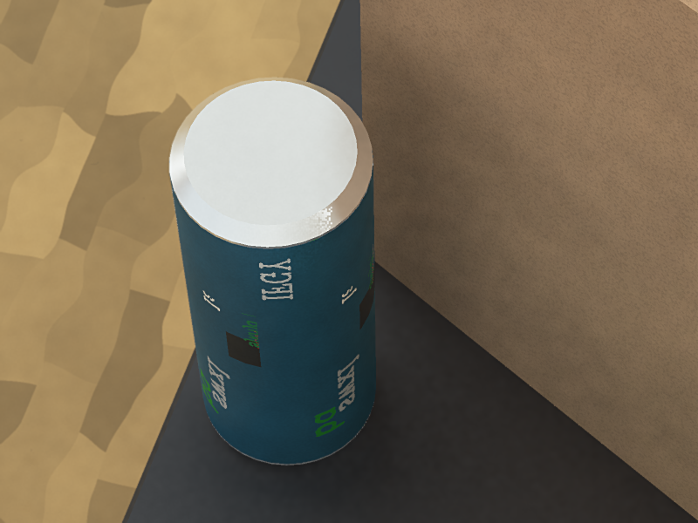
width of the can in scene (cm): 5
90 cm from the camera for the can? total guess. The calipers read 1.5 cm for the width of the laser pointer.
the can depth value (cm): 60
